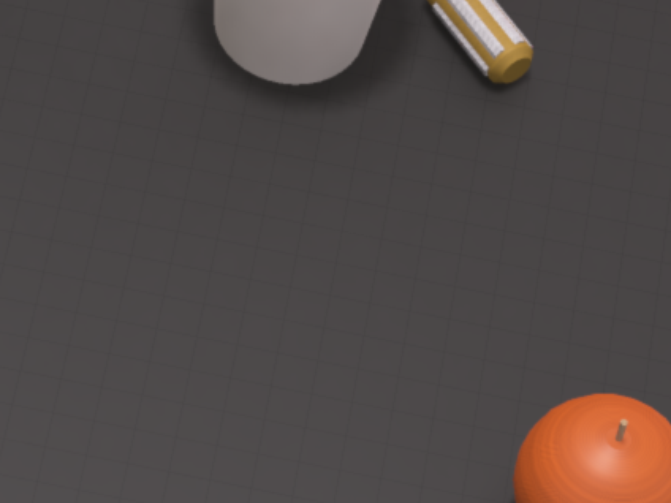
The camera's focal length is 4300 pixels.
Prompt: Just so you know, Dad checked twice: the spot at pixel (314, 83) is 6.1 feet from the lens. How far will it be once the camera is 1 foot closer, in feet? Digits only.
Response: 5.1

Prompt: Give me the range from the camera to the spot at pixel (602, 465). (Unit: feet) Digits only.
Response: 5.5

